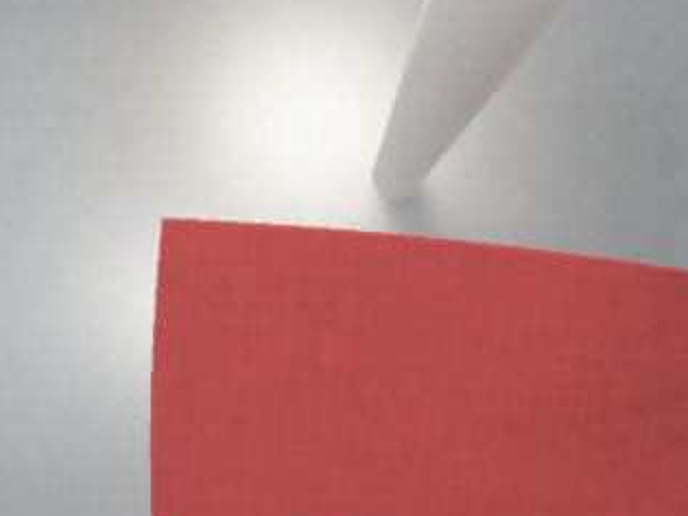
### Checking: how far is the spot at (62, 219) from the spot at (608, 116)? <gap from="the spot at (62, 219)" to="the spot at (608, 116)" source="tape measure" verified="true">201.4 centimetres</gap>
Taking depth into account, the spot at (62, 219) and the spot at (608, 116) are 201.4 centimetres apart.

